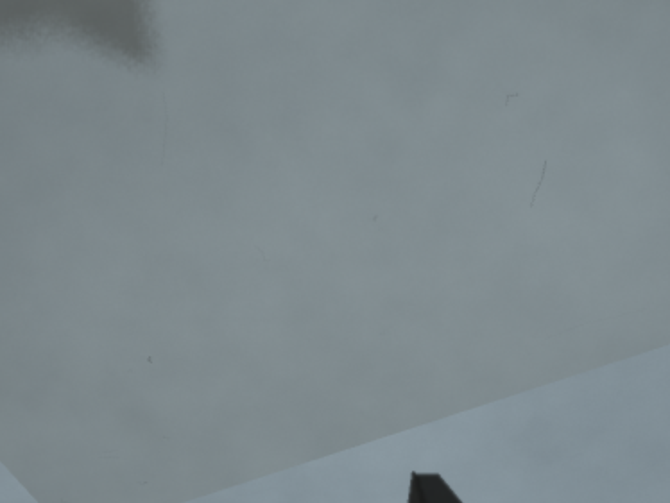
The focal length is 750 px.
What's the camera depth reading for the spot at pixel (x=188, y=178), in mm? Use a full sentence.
The depth of the spot at pixel (x=188, y=178) is 226 mm.
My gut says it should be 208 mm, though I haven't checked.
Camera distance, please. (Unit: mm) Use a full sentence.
The range from the camera to the spot at pixel (x=188, y=178) is 226 mm.
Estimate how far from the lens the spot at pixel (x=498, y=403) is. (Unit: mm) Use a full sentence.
The spot at pixel (x=498, y=403) has a depth from the camera of 279 mm.
